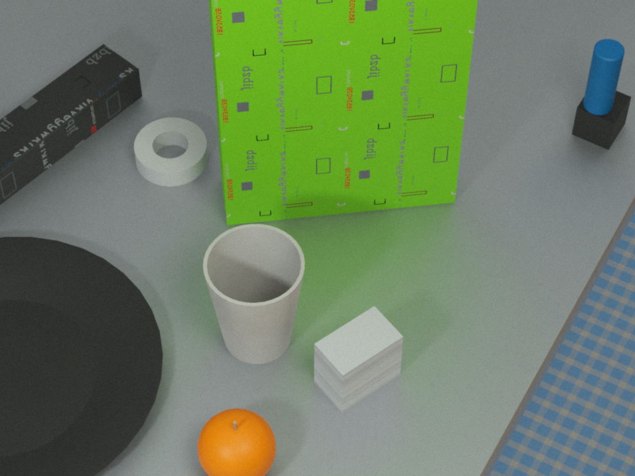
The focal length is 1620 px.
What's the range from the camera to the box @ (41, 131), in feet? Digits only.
4.7

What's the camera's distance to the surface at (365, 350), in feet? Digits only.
4.2

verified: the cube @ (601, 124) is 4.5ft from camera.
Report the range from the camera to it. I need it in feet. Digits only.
4.5

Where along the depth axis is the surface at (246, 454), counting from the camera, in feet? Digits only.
3.8

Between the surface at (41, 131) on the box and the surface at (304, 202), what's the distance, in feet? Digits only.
0.8

